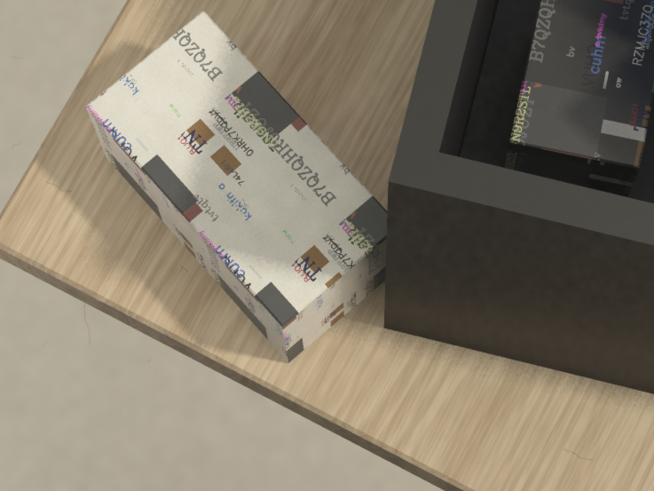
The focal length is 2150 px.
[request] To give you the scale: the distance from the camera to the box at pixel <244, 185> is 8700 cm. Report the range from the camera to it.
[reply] That 8700 cm doesn't fit this picture. I'd estimate 85.6 cm.
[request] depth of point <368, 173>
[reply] 93.2 cm
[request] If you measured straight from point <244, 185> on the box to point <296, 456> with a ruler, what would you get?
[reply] 74.1 cm
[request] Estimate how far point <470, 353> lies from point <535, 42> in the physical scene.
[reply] 13.7 cm
